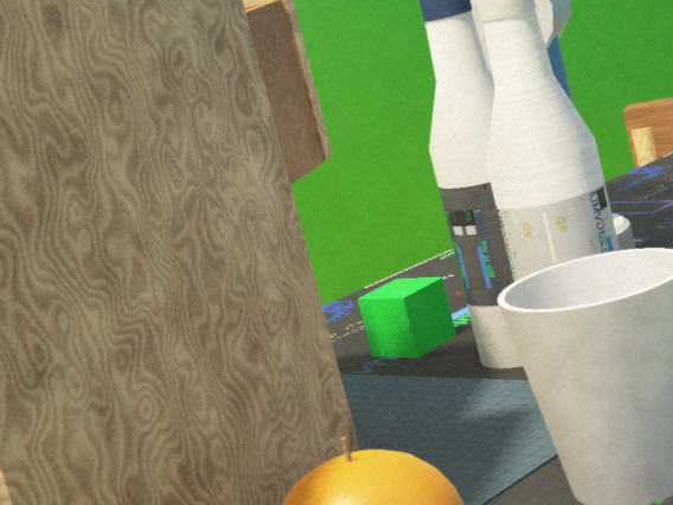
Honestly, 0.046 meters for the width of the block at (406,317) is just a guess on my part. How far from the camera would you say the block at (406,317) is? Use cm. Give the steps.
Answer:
True span: about 5.8 cm
Opposite edges: (365, 328), (450, 307)
Apparent span = sqrt((450 - 365)^2 + (328 - 307)^2) = 88 px
Focal length: about 1660 px
Depth = focal length * true span / apparent span = 1660 * 5.8 / 88 = 109.4 cm
